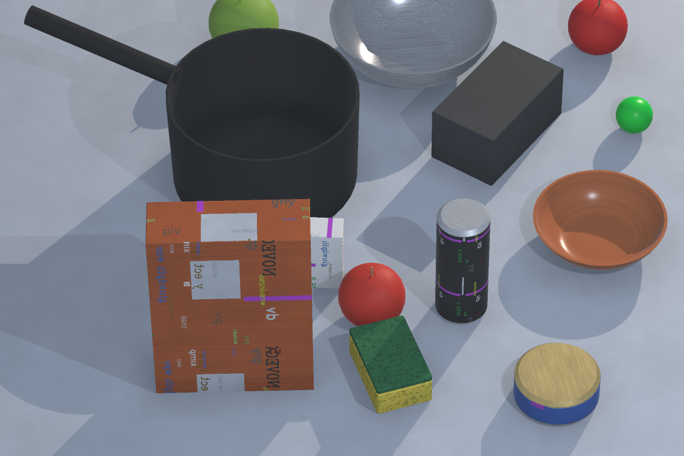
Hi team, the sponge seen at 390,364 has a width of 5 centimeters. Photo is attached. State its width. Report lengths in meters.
0.05 m

